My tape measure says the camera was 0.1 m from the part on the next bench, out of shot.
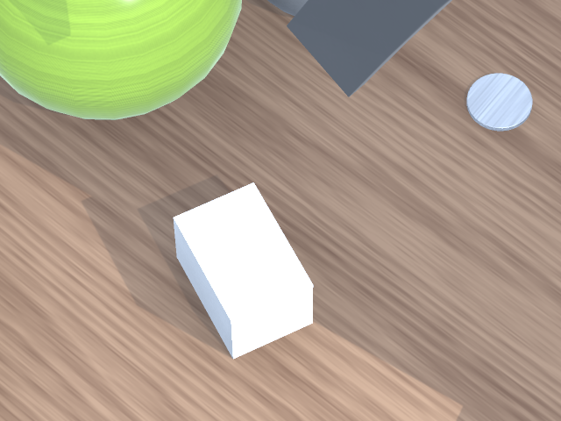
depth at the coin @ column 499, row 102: 0.76 m.
